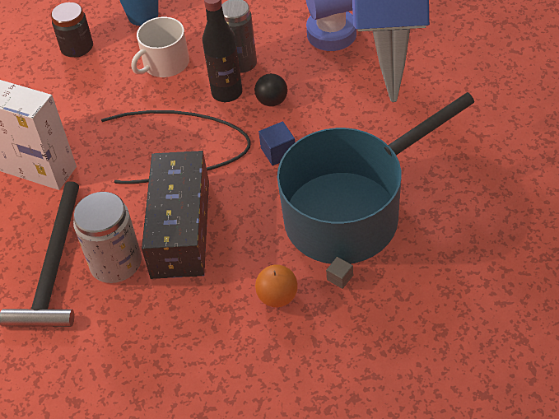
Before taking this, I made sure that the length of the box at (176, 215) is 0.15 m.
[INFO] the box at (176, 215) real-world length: 0.15 m.
